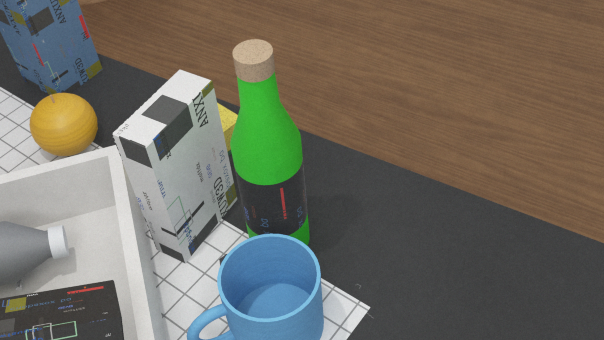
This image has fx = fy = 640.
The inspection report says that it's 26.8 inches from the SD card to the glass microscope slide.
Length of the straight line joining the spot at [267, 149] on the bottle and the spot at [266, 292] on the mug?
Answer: 6.1 inches
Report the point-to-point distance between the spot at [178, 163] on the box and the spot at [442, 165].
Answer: 44.6 inches
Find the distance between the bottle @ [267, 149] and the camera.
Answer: 20.3 inches
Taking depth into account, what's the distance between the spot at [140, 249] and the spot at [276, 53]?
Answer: 56.6 inches
